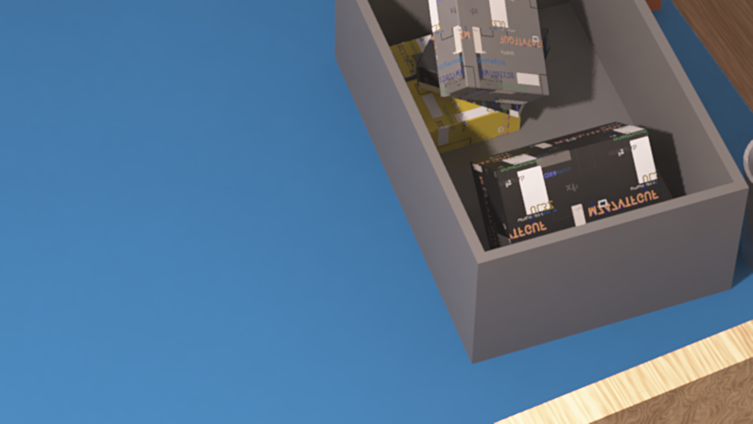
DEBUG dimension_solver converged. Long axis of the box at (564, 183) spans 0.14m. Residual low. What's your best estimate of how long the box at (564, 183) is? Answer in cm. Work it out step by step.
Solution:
Real size ~ 14.0 cm (from the question)
So the length is 14.0 cm.
